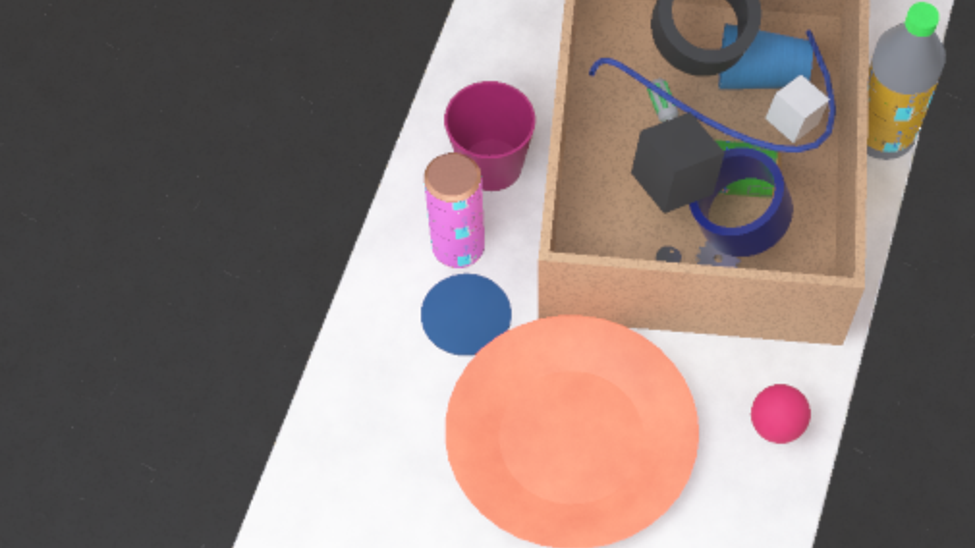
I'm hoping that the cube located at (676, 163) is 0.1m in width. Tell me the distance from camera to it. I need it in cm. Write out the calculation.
True size ≈ 7.9 cm
Opposite edges: (643, 188), (709, 135)
Size in pixels = √((709 − 643)² + (188 − 135)²) = 85 px
Focal length ≈ 1660 px
Depth = focal length × true size / size in pixels = 1660 × 7.9 / 85 = 154.3 cm
